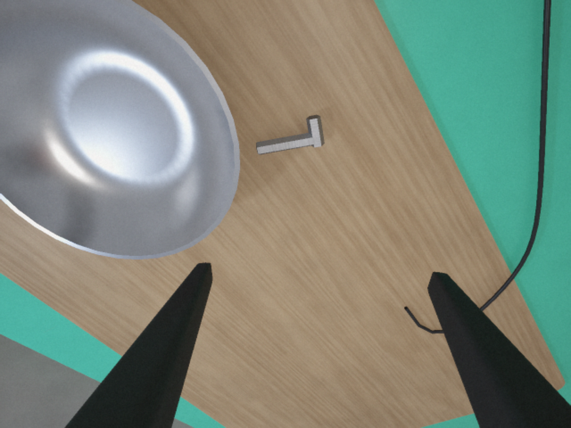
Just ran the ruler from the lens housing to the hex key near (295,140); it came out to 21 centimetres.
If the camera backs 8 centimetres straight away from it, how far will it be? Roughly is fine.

That comes to 29 centimetres.

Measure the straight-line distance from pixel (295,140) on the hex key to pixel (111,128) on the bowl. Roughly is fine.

Straight-line distance, pixel (295,140) on the hex key to pixel (111,128) on the bowl: 11 centimetres.

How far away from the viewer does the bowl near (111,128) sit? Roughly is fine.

The camera sees the bowl near (111,128) at a depth of 22 centimetres.

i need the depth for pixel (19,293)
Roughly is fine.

The scene depth at pixel (19,293) is 31 centimetres.

